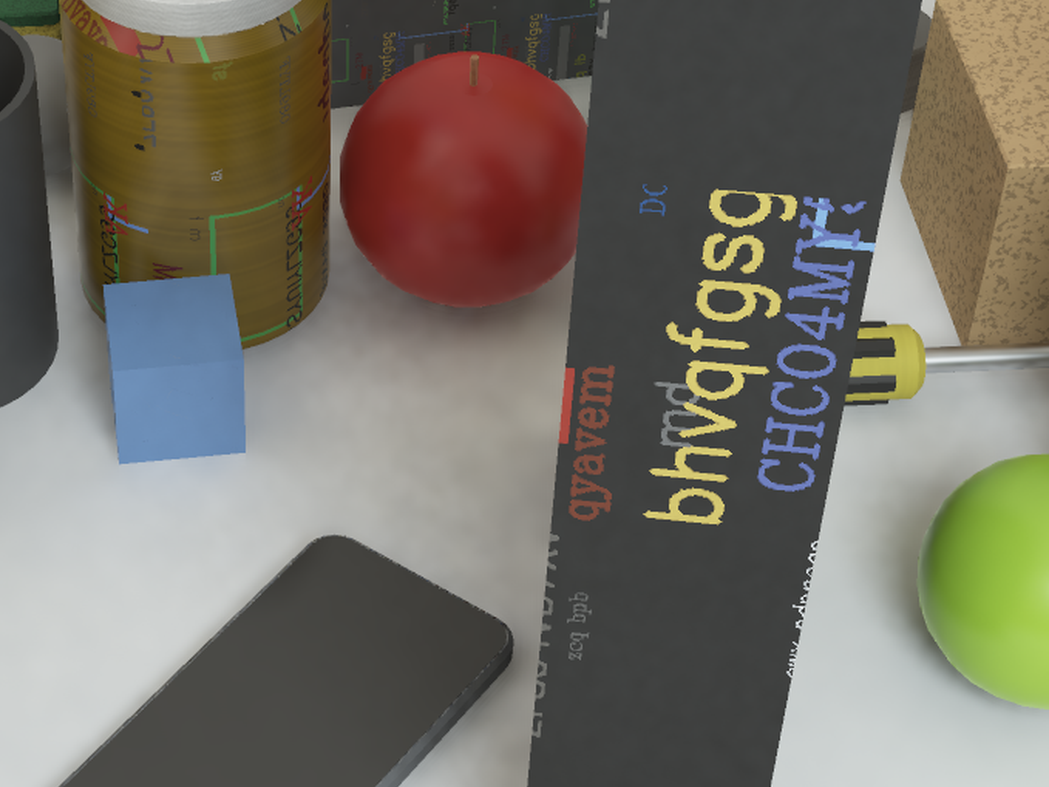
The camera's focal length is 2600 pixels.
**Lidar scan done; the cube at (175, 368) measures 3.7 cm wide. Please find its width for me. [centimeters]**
3.7 cm.

